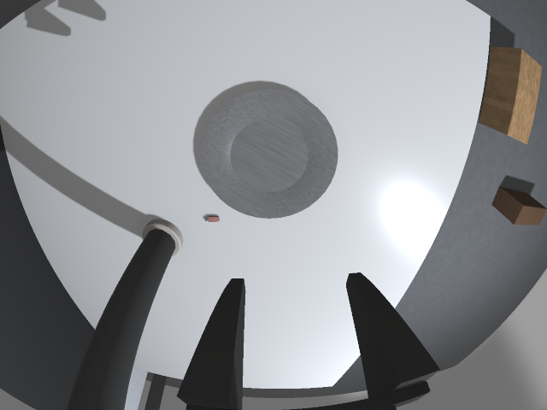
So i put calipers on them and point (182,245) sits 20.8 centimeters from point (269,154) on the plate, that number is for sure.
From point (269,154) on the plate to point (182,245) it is 20.8 centimeters.
